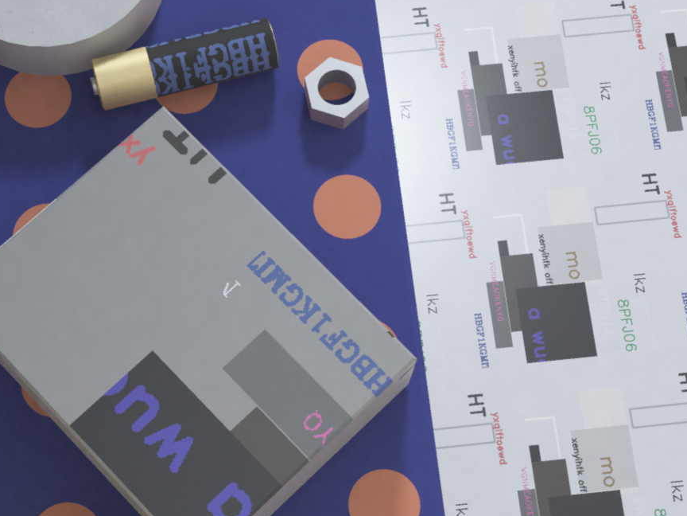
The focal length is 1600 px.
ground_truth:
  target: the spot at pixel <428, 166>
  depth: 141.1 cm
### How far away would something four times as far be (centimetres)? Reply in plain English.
That comes to 564.4 cm.

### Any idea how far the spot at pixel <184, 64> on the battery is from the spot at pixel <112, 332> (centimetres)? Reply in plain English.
It comes to 9.3 cm.

